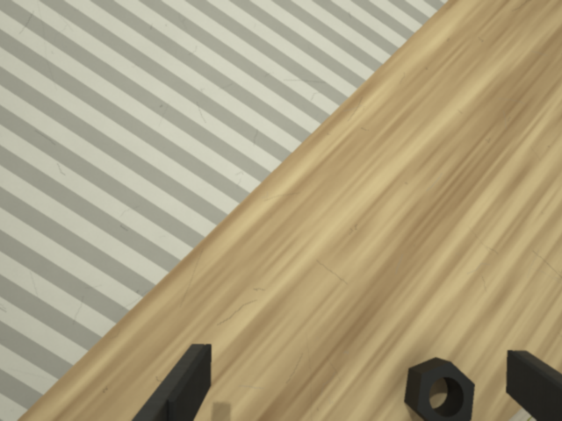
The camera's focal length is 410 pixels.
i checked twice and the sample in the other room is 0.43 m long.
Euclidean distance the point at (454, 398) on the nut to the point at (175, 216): 0.151 m.
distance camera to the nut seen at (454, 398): 0.181 m.
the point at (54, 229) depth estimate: 0.179 m.
